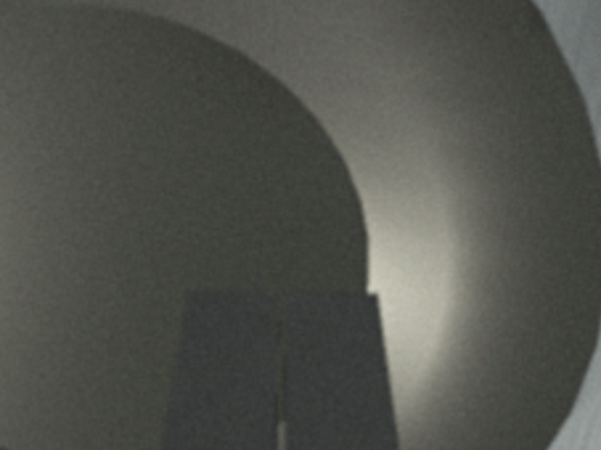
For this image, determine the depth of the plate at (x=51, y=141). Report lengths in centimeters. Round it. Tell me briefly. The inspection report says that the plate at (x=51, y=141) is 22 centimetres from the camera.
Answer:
22 centimetres from the camera.
